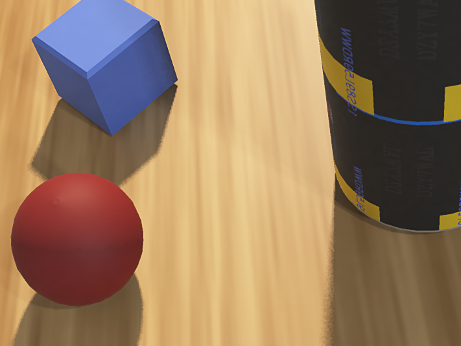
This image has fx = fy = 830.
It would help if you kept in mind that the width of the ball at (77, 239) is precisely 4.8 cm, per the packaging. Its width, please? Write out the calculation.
Actual size ≈ 4.8 cm (from the question)
There's nothing to calculate: the width is 4.8 cm.
